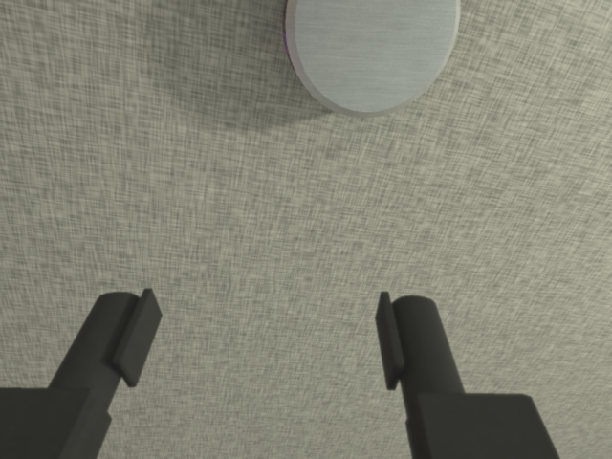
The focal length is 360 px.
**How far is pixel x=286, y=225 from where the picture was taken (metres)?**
Pixel x=286, y=225 has a depth from the camera of 0.259 m.

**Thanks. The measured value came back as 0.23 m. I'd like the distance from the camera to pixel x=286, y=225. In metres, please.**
Along the camera's viewing axis, pixel x=286, y=225 is 0.23 m out.

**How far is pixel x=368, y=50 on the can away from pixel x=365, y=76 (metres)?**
Straight-line distance, pixel x=368, y=50 on the can to pixel x=365, y=76: 0.011 m.

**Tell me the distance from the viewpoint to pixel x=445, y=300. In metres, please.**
In camera coordinates, pixel x=445, y=300 has a depth of 0.278 m.

